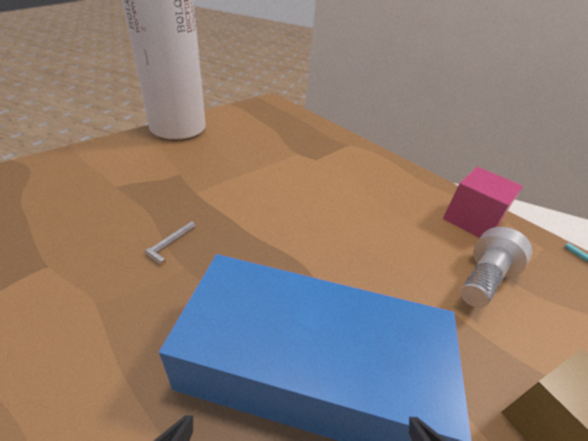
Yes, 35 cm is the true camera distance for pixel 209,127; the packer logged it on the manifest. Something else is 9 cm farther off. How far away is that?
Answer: Going by the figure you gave, it's 44 cm.
